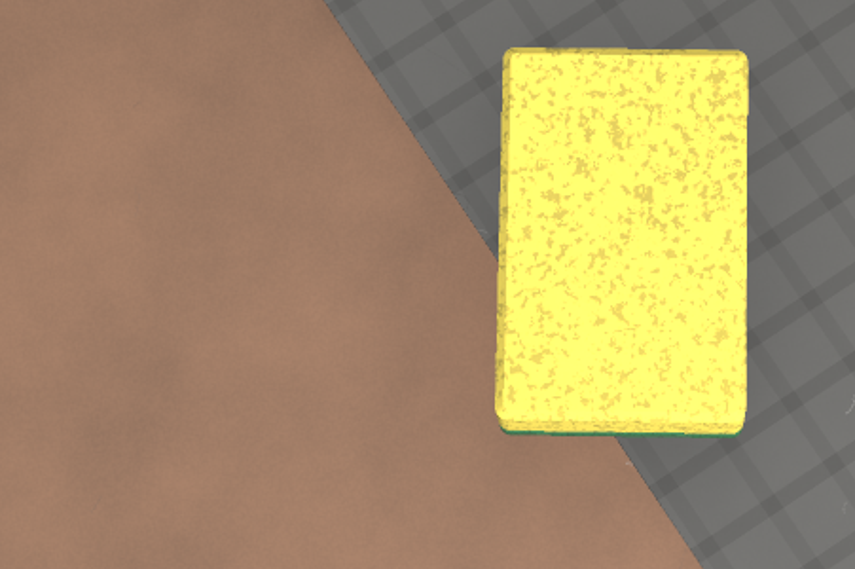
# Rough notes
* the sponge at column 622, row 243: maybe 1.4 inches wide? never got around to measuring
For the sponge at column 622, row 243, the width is 2.2 inches.
